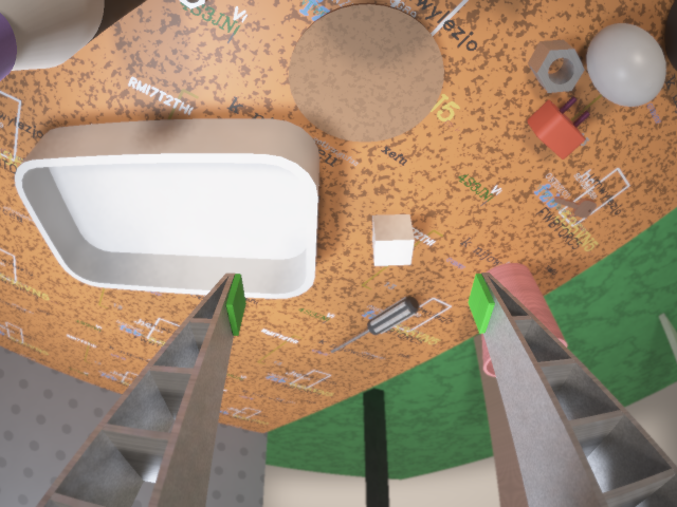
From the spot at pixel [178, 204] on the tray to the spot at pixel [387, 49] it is 215 mm.
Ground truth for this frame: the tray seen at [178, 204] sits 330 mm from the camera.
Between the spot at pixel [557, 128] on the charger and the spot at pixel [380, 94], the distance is 127 mm.
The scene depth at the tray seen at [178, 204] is 330 mm.
